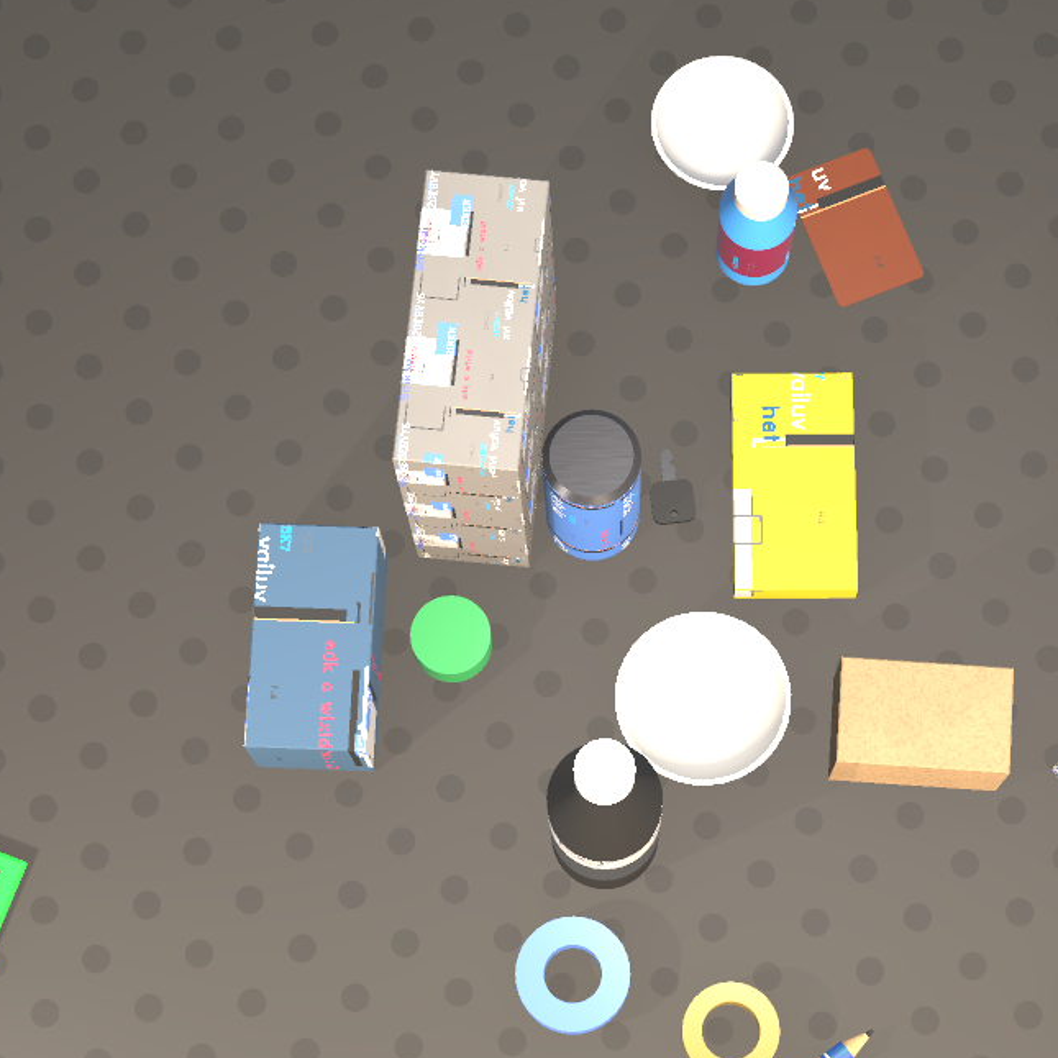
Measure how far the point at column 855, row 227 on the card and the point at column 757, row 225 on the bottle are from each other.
~0.11 meters
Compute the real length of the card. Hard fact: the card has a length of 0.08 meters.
0.08 meters
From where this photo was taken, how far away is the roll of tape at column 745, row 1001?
~1.56 meters
